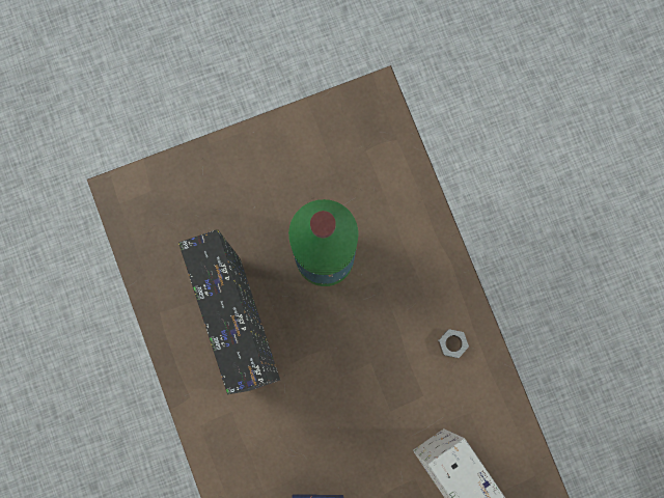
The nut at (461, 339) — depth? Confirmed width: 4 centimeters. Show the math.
True size = 4.0 cm, as given
Edges: (438, 340), (467, 346)
Apparent size = √((467 - 438)² + (346 - 340)²) = 30 px
Focal length ≈ 920 px
Depth = focal length · true size / apparent size = 920 · 4.0 / 30 = 122.7 cm
